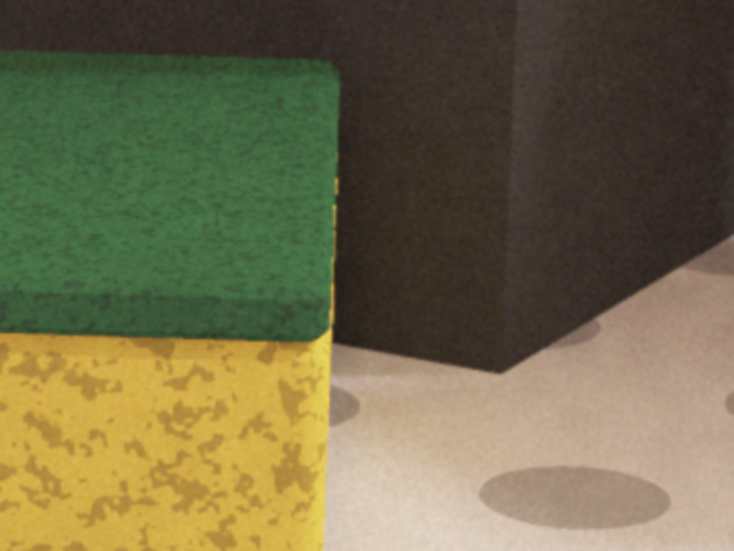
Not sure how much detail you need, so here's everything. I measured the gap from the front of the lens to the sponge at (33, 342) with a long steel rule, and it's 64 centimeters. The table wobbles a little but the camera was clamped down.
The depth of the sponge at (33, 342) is 64 centimeters.
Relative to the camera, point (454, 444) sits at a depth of 73.2 centimeters.
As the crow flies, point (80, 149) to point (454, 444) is 7.8 centimeters.
